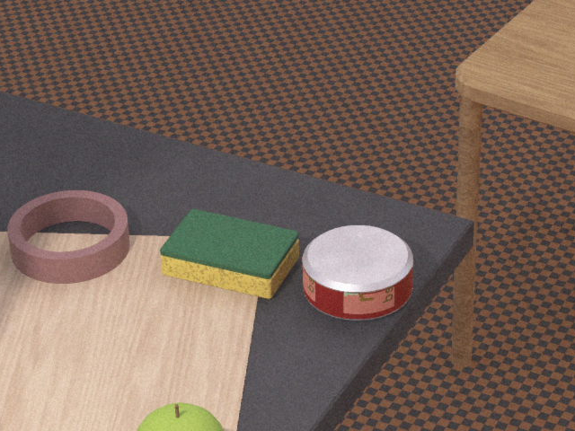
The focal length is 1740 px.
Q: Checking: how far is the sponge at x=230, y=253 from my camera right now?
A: 1.35 m
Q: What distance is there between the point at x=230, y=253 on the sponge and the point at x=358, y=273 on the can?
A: 0.11 m
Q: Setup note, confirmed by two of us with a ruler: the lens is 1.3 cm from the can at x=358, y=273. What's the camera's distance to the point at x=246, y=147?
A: 2.88 m
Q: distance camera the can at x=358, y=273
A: 1.3 cm can't be right. It looks like about 1.31 m.
